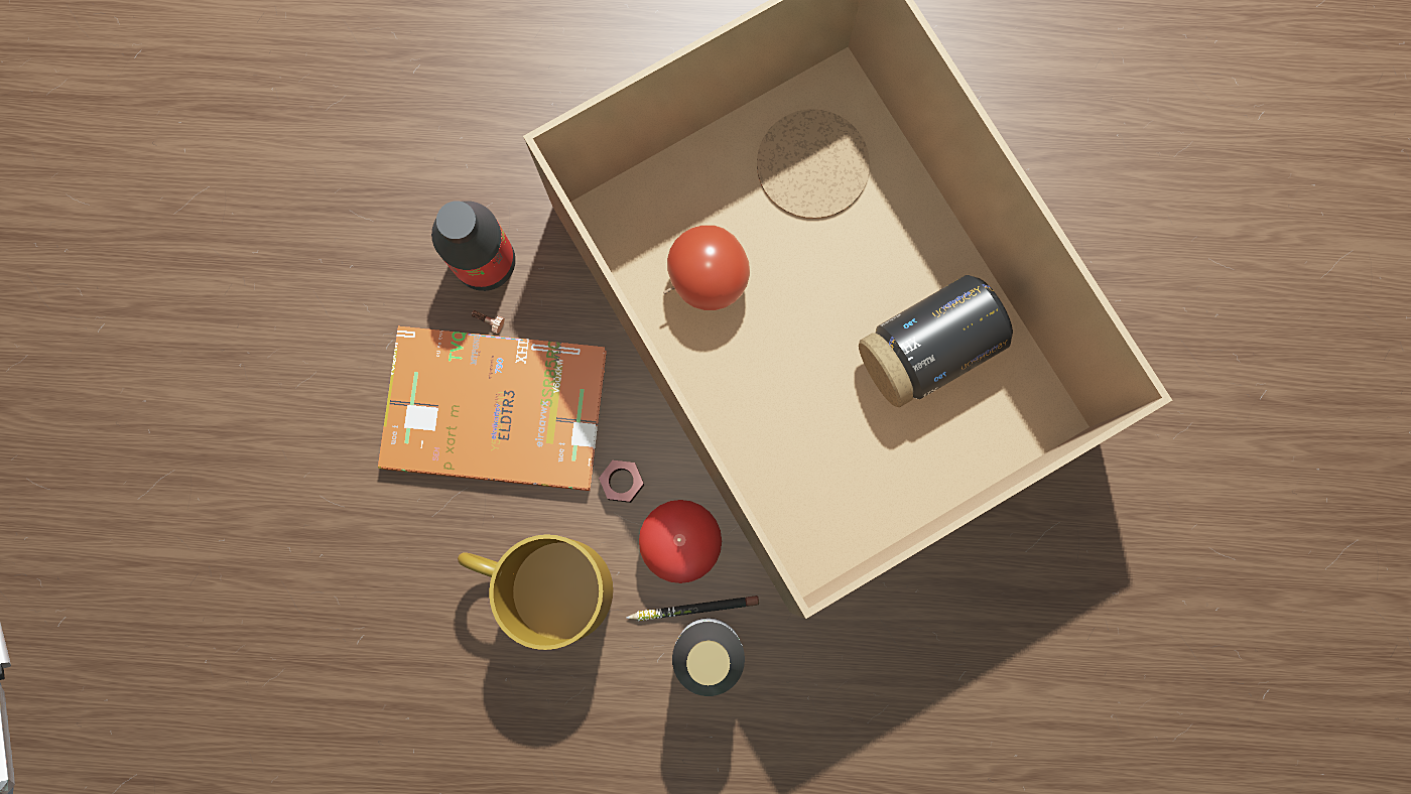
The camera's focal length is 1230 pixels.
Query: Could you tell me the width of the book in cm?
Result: 11.9 cm
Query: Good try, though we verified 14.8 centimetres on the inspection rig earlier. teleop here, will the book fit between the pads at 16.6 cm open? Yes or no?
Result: yes
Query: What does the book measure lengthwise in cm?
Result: 21.7 cm
